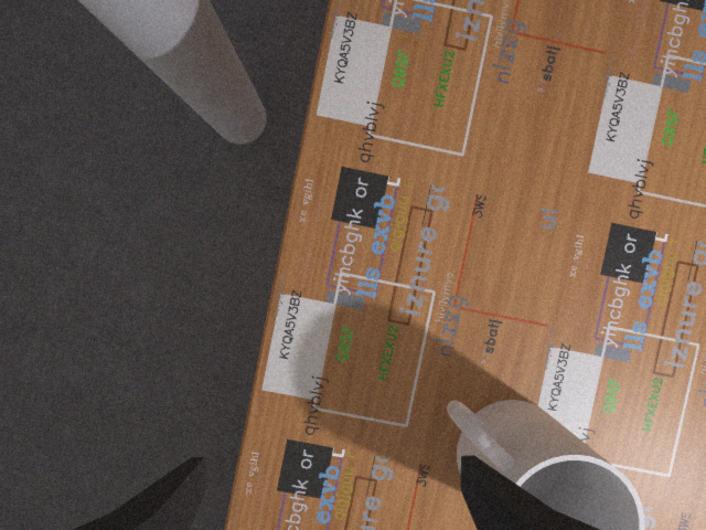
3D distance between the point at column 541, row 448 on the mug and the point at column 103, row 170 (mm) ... 896
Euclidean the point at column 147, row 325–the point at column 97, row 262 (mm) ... 138
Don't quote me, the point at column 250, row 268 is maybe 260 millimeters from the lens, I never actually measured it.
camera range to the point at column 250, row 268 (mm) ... 1011
